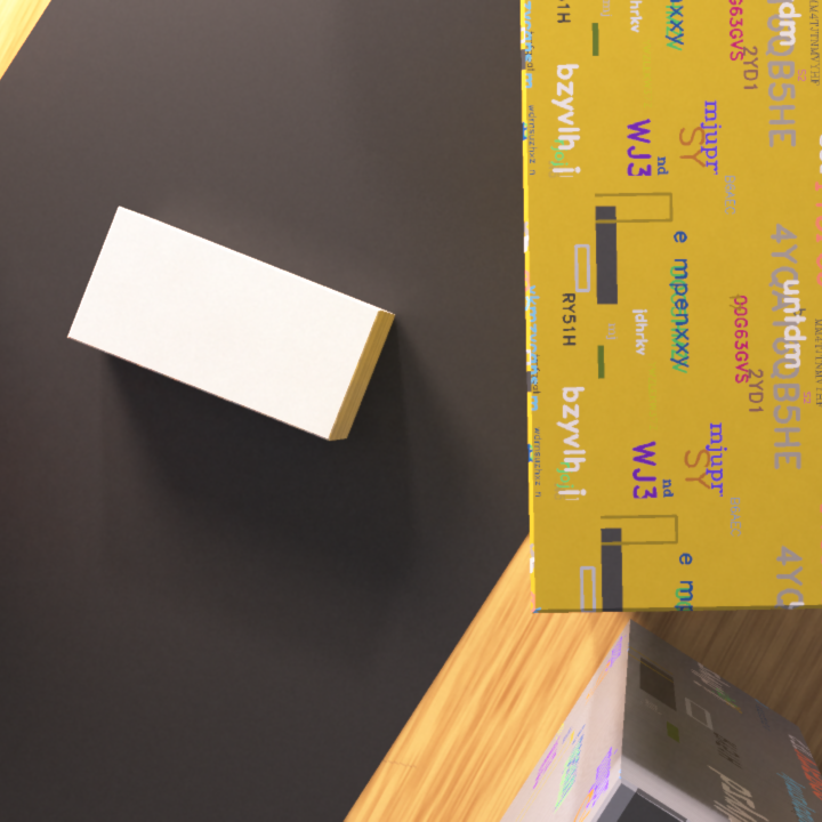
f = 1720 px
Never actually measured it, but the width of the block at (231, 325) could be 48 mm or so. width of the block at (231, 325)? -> Approx. 40 mm.
